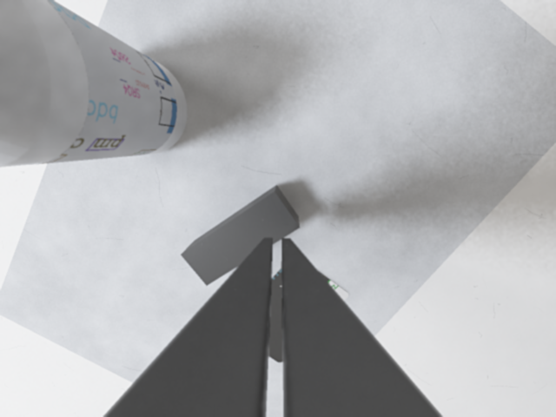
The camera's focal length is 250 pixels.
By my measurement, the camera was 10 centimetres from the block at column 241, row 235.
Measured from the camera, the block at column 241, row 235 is 10 centimetres away.
